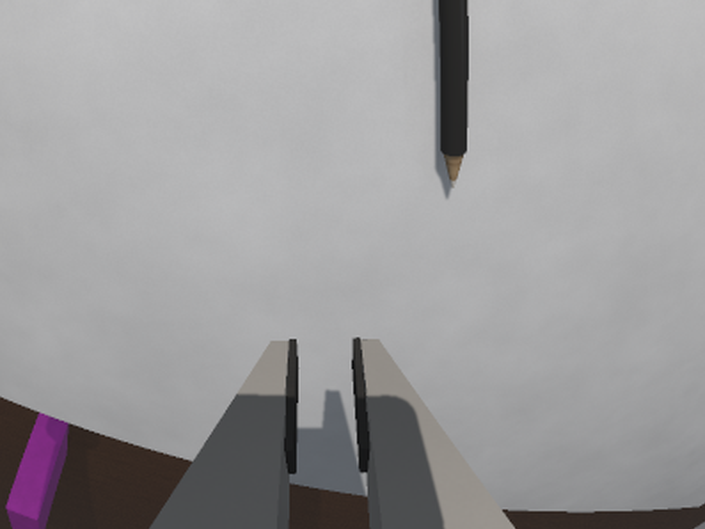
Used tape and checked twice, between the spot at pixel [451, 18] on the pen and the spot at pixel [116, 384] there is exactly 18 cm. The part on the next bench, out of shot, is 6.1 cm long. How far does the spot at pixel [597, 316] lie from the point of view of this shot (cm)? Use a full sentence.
Along the camera's viewing axis, the spot at pixel [597, 316] is 17.8 cm out.
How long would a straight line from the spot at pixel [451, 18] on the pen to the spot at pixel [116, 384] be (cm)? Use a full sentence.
A string stretched from the spot at pixel [451, 18] on the pen to the spot at pixel [116, 384] would measure 18 cm.
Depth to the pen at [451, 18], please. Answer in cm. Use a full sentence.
The camera sees the pen at [451, 18] at a depth of 10.2 cm.
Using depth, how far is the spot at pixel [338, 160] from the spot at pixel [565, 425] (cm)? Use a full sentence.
As the crow flies, the spot at pixel [338, 160] to the spot at pixel [565, 425] is 18.1 cm.
